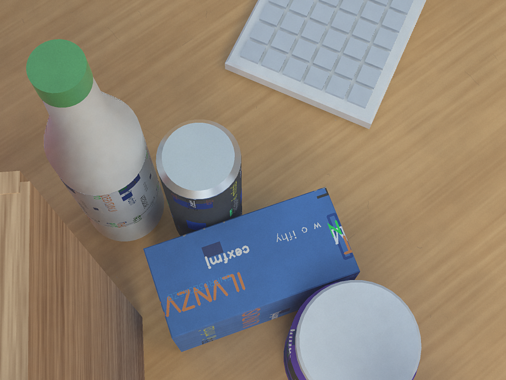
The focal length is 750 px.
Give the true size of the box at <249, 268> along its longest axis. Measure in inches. ~5.1 inches
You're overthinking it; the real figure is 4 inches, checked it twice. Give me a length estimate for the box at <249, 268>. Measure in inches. 4 inches
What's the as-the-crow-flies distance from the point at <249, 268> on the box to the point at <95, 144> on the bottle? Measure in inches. ~4.2 inches
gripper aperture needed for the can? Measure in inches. ~1.6 inches
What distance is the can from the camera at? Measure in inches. ~14.2 inches
